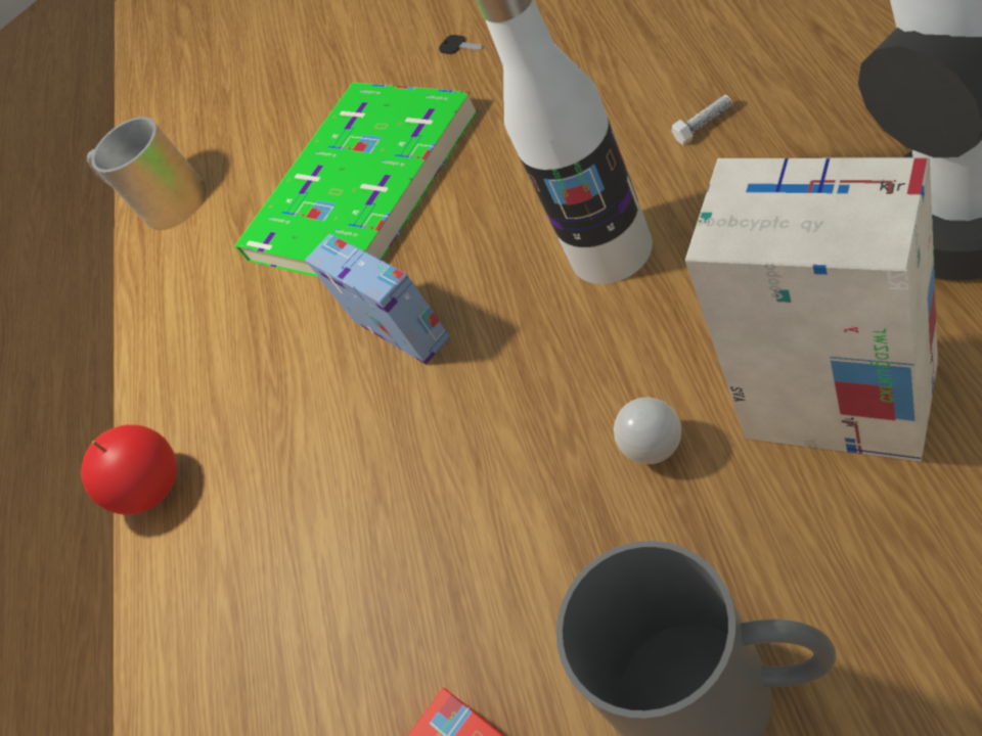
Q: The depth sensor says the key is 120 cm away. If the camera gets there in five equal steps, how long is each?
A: 24 cm.
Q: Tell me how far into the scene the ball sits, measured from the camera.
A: 75.4 cm.
